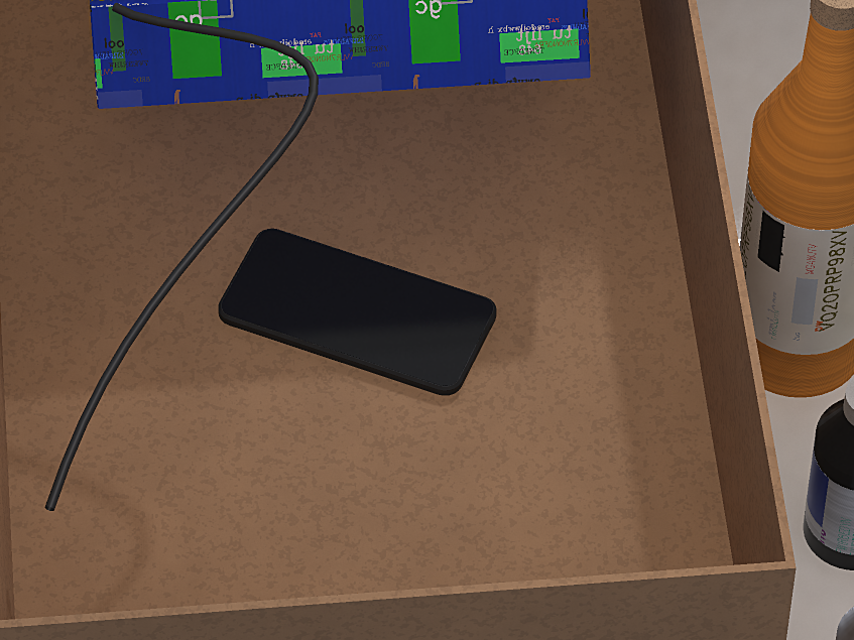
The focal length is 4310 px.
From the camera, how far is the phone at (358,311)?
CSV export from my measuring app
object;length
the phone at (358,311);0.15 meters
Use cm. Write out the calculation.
Physical span: about 15.0 cm (from the question)
Opposite edges: (236, 271), (479, 351)
Span in the image = sqrt((479 - 236)^2 + (351 - 271)^2) = 256 px
Depth = focal length * physical span / span in the image = 4310 * 15.0 / 256 = 252.5 cm
